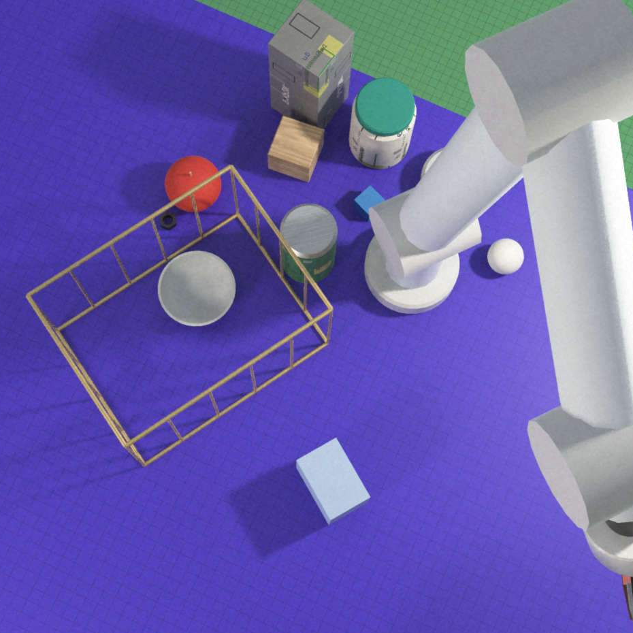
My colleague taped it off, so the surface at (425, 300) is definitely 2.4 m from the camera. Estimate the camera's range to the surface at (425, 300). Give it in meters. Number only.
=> 2.4
